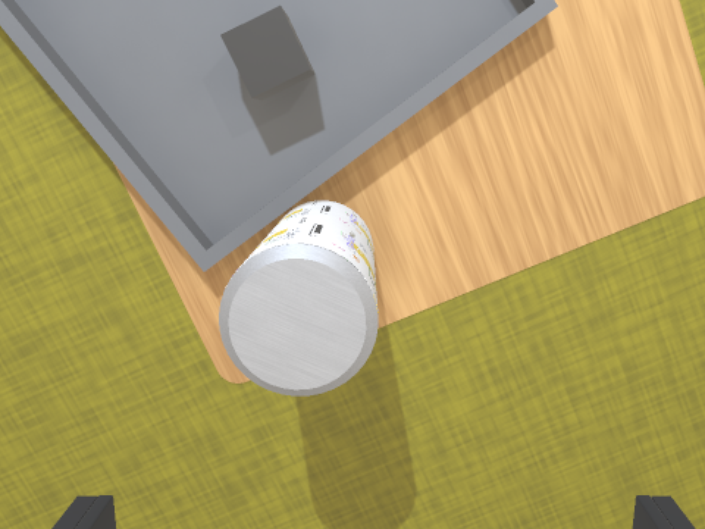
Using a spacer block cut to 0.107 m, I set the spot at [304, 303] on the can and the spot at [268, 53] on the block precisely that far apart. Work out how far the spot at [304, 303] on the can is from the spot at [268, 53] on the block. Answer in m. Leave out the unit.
0.107
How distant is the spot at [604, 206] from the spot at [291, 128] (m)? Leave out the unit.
0.133
